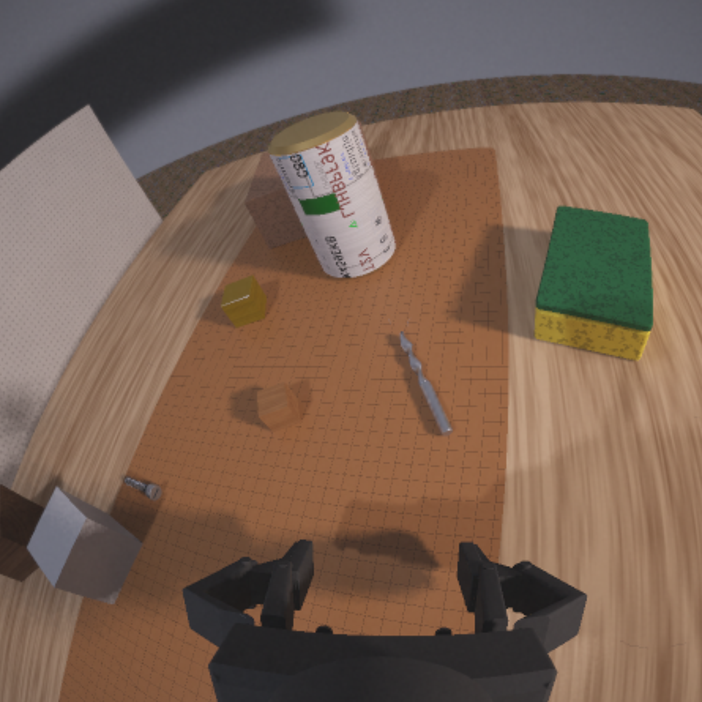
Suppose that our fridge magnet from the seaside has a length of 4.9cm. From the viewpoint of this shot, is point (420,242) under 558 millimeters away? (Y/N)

Y

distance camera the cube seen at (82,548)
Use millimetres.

I'd estimate 187 millimeters.

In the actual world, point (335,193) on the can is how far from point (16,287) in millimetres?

~550 millimeters

